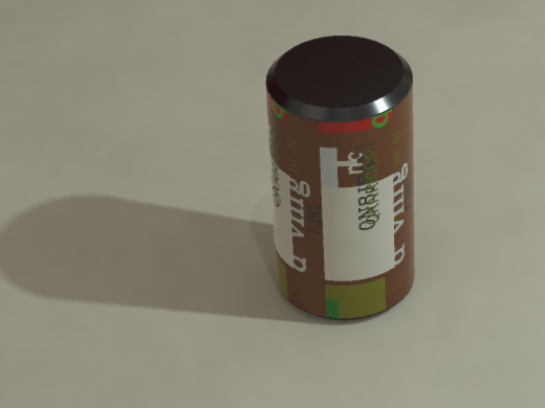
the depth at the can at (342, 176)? about 104.3 centimetres
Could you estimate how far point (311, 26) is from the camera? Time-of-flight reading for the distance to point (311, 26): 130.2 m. 130.2 m can't be right. It looks like about 130.2 centimetres.
